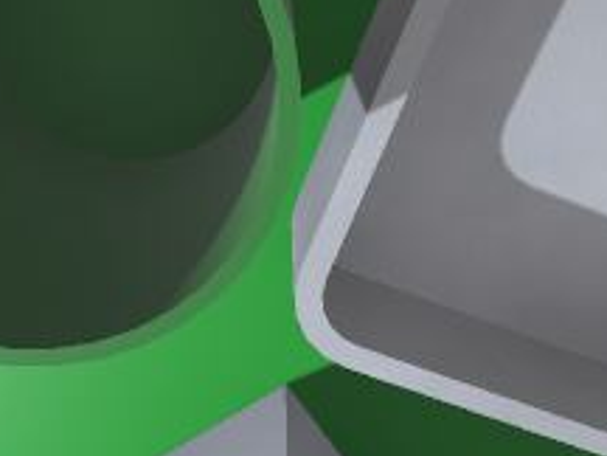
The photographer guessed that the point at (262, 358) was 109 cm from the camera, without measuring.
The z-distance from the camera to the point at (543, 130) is 23 cm.
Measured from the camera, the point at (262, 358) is 26 cm away.
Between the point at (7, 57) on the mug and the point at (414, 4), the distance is 11 cm.
